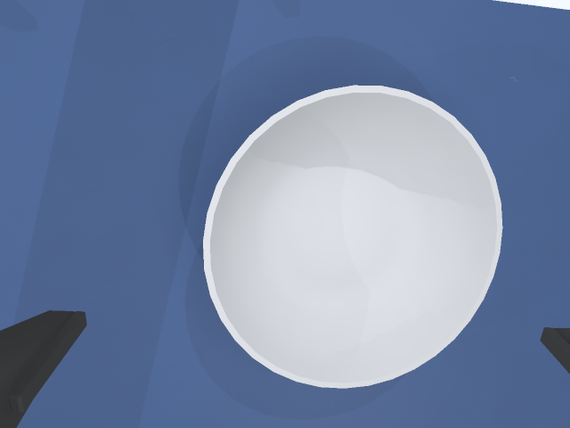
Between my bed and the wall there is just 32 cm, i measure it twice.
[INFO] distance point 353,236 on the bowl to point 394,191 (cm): 3
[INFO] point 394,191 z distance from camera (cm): 23
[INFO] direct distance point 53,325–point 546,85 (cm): 26
